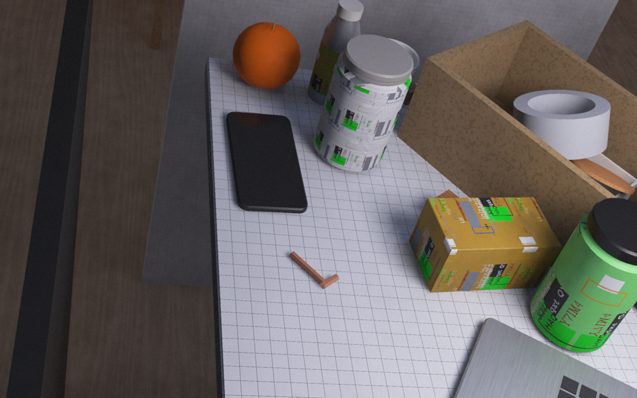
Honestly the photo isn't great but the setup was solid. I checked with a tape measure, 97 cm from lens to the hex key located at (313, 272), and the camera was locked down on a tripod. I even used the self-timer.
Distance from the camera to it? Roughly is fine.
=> You said it's 97 cm.
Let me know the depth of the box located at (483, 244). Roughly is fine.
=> It's 97 cm away.
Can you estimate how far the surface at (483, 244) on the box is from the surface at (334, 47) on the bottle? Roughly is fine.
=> Straight line: 34 cm.
